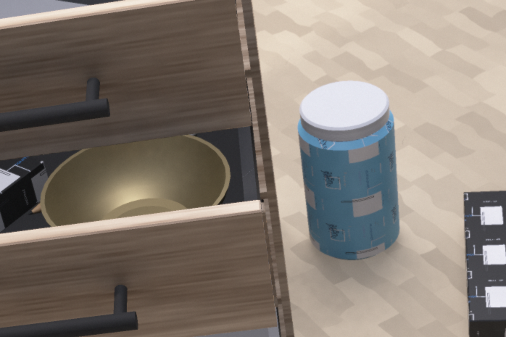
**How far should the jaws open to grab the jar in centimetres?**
About 8.1 centimeters

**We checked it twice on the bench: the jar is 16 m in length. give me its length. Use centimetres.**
I think there's been a mix-up: it looks like 16 centimeters, not 16 m.

